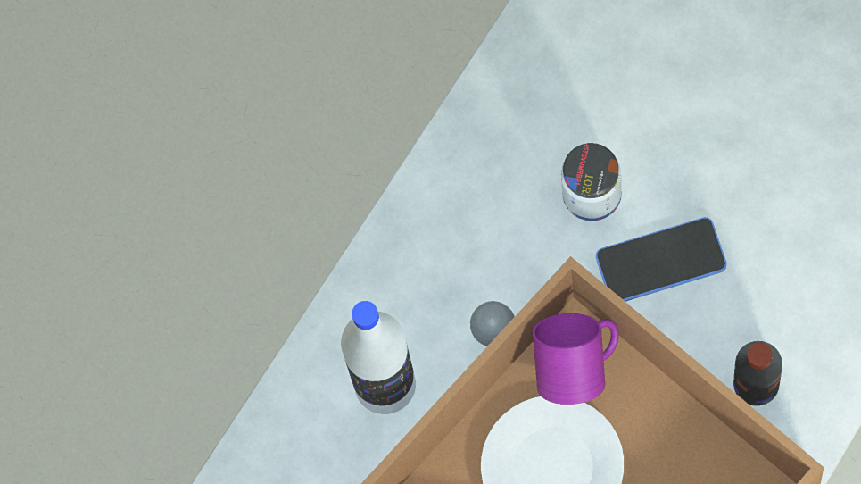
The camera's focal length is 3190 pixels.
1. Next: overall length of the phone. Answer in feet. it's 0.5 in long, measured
0.5 in can't be right. It looks like about 0.5ft.
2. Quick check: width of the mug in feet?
0.3ft
